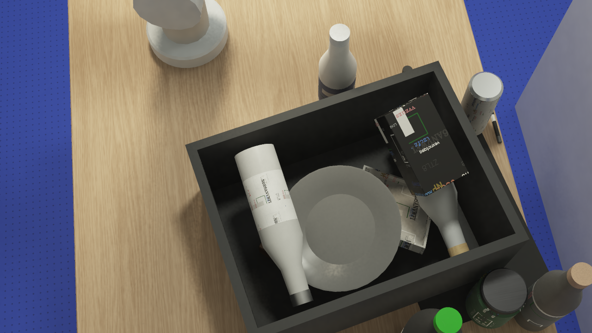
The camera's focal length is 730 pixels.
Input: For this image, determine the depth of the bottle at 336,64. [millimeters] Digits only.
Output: 1110
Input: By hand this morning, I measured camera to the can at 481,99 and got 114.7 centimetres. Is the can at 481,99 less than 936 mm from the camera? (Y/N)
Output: N
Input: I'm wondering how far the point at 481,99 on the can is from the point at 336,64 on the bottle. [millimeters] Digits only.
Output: 234
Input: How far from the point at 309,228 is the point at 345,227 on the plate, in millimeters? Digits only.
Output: 56
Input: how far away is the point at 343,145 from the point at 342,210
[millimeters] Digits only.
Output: 186
